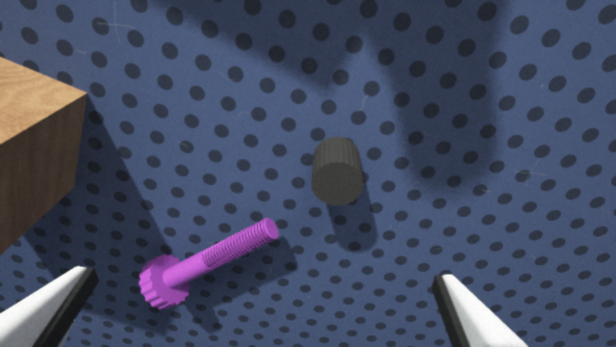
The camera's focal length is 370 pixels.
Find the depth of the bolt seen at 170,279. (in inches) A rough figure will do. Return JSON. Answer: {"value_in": 7}
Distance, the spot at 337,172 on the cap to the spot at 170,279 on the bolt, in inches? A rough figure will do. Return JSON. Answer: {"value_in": 4}
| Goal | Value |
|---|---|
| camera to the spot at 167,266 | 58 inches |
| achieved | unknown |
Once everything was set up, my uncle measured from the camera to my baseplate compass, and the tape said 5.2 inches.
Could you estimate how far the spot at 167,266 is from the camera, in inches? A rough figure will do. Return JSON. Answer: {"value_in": 7}
